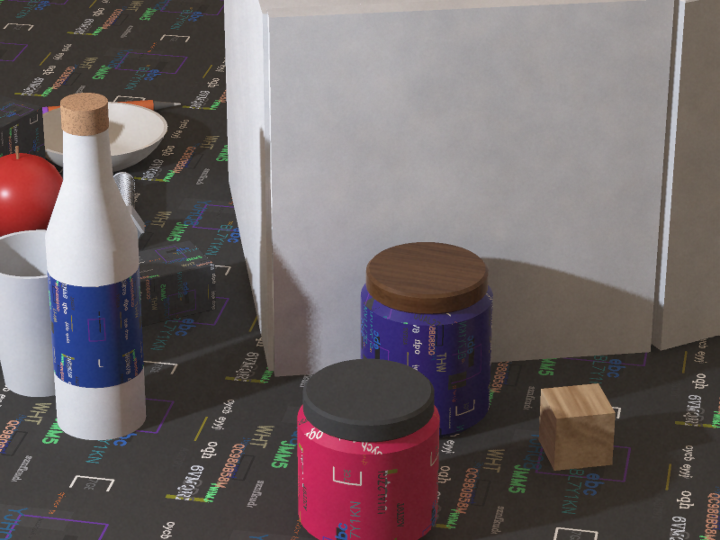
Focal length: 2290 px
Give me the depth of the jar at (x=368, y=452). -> 4.5 ft
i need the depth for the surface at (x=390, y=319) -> 4.9 ft
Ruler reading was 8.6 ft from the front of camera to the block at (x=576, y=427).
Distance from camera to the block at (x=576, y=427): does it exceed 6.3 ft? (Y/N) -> Y
